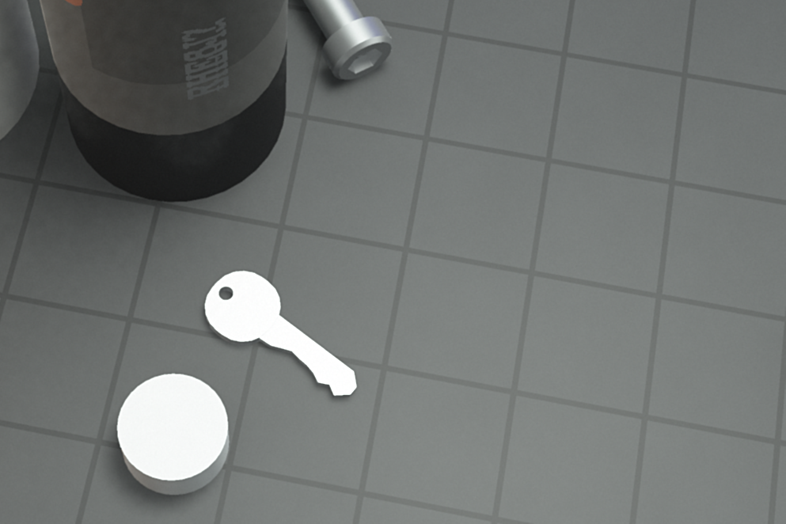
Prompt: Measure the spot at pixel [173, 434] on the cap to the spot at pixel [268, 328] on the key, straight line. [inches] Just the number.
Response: 1.6

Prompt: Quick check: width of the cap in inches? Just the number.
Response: 1

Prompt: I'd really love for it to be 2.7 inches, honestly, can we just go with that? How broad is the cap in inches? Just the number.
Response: 1

